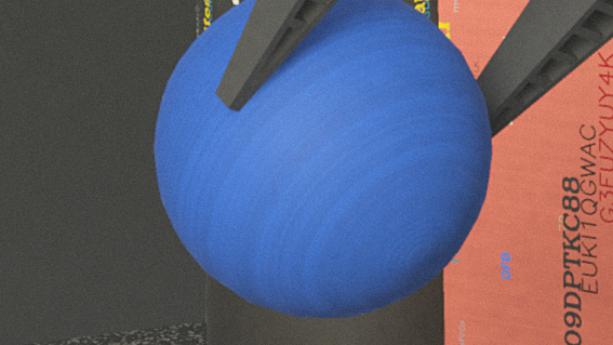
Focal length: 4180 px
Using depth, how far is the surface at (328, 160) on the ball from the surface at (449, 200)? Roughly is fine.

Around 0.03 metres, point to point.

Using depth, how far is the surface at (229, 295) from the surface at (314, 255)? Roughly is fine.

Just about 0.35 metres.

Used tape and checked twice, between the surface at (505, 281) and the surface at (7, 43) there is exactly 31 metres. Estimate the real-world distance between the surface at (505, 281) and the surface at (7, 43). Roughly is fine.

I think there's been a mix-up: it looks like 0.4 metres, not 31 metres.

